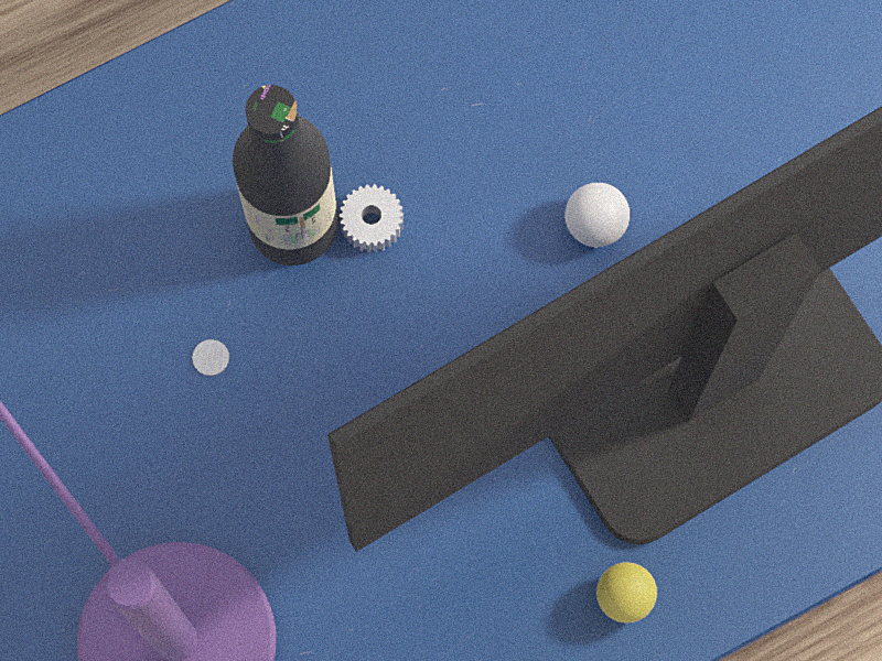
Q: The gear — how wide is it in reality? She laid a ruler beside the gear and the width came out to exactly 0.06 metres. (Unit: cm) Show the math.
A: Real span = 6.0 cm, as given
So the width is 6.0 cm.
